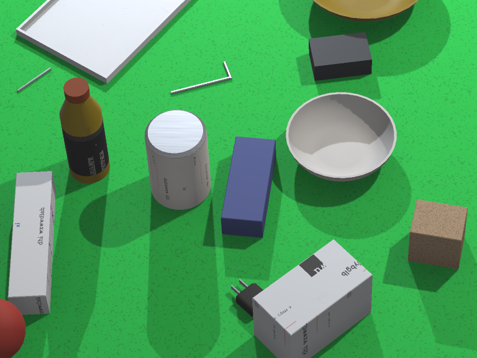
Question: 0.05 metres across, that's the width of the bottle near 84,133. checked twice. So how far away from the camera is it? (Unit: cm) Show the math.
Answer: Physical size ≈ 5.0 cm (your figure)
Edges: (63, 133), (104, 127)
Size in pixels = √((104 - 63)² + (133 - 127)²) = 41 px
Focal length ≈ 1690 px
Distance = focal length × physical size / size in pixels = 1690 × 5.0 / 41 = 206.1 cm
